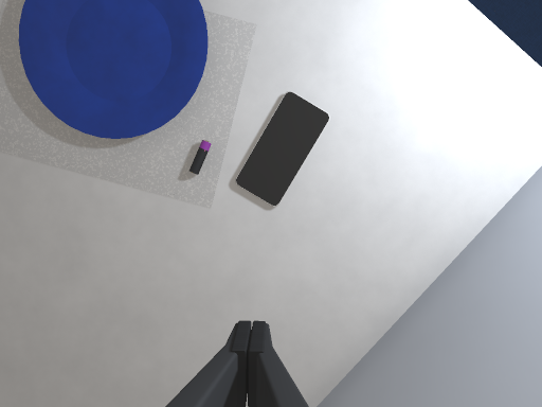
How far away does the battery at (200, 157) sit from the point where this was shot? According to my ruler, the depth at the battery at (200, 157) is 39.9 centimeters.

39.9 centimeters

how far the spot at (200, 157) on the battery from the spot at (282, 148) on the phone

~11.9 centimeters

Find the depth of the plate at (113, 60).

~40.2 centimeters

